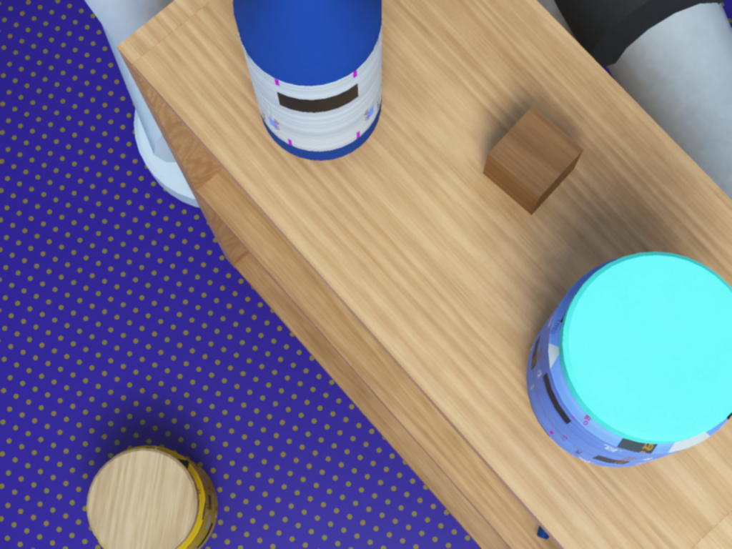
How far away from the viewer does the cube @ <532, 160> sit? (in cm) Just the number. 58
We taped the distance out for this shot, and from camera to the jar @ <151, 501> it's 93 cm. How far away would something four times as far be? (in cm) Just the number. 372
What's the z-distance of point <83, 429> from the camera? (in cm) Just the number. 104
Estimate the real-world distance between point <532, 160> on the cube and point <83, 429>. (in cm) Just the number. 58
